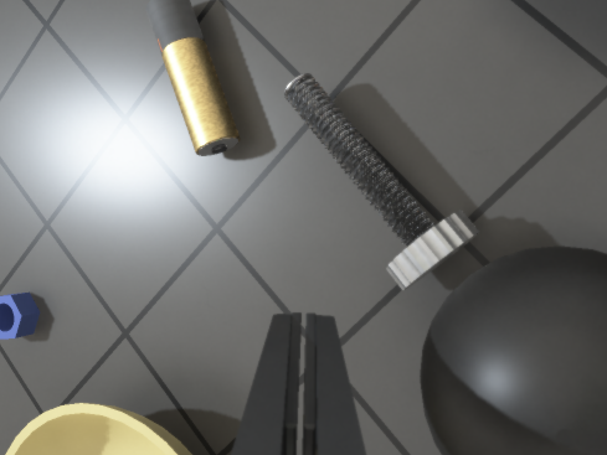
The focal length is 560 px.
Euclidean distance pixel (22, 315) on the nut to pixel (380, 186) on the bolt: 5.7 inches
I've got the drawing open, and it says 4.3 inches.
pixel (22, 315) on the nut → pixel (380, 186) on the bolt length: 4.3 inches
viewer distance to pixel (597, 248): 4 inches
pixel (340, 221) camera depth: 4.8 inches
